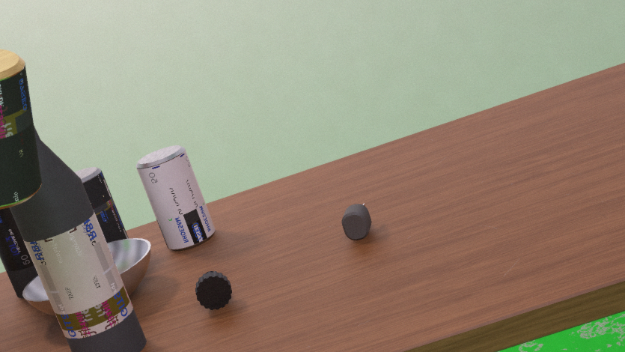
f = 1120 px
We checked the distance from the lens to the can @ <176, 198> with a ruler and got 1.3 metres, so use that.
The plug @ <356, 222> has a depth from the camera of 1.157 metres.
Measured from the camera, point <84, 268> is 1.026 metres away.
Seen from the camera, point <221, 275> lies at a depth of 1.103 metres.
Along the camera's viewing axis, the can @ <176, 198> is 1.3 metres out.
